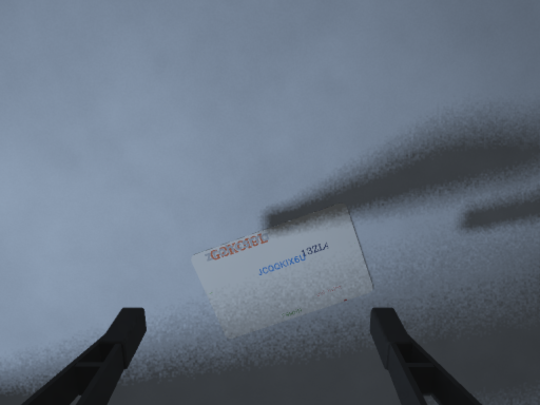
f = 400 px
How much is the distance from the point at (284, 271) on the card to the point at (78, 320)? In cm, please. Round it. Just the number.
12
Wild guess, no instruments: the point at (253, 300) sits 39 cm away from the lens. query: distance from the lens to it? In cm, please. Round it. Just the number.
22
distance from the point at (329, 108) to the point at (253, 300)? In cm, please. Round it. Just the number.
11
